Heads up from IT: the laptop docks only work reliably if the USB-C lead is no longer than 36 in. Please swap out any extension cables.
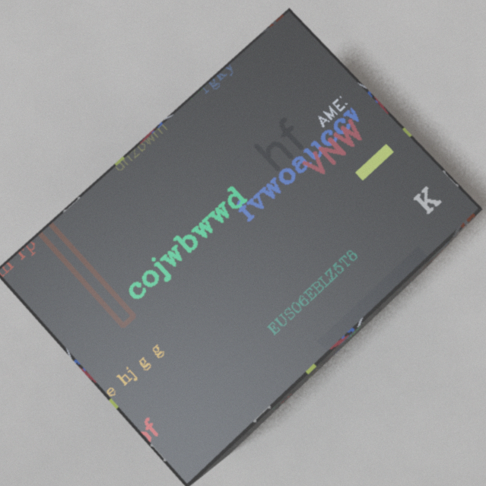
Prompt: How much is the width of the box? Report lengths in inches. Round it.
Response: ~4 in

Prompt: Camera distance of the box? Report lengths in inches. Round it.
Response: ~12 in

